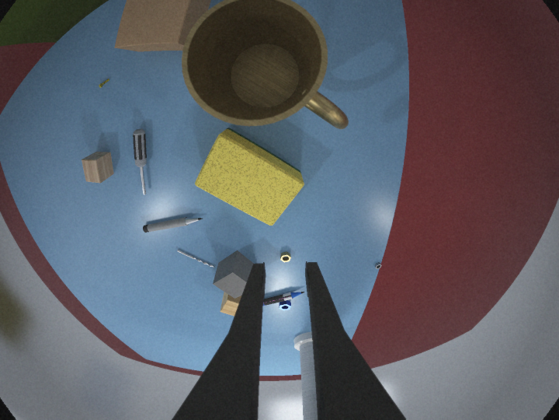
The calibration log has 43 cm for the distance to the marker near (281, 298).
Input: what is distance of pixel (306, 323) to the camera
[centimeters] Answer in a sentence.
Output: Pixel (306, 323) sits 52.2 cm from the camera.
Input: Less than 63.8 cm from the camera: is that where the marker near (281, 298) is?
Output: yes
